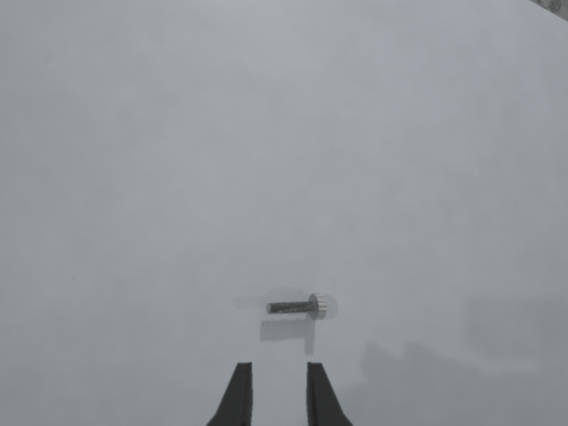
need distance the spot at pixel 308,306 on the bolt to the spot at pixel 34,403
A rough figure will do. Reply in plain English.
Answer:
Straight-line distance, the spot at pixel 308,306 on the bolt to the spot at pixel 34,403: 0.13 metres.
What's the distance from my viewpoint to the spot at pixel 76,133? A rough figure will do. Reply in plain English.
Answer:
The depth at the spot at pixel 76,133 is 0.18 metres.
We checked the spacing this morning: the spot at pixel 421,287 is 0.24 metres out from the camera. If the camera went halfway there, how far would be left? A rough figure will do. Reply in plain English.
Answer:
That would be 0.12 metres.
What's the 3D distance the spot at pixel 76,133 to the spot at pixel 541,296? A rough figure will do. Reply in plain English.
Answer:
Taking depth into account, the spot at pixel 76,133 and the spot at pixel 541,296 are 0.34 metres apart.
